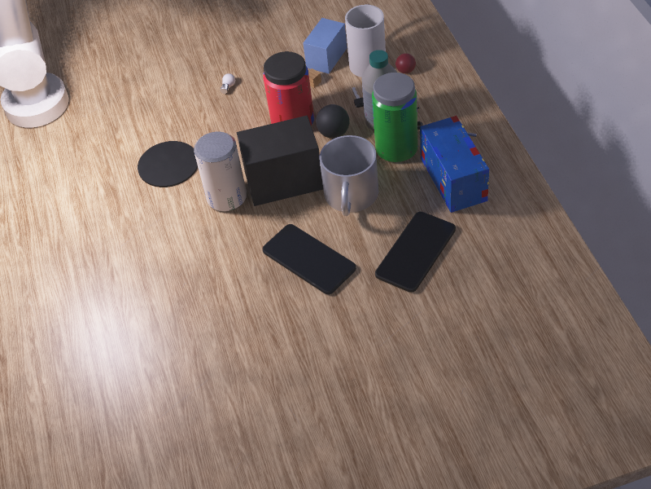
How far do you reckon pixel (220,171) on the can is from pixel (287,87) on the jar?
19 cm.
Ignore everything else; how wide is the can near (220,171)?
6 cm.
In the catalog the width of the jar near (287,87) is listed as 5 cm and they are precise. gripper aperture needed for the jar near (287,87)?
5 cm.
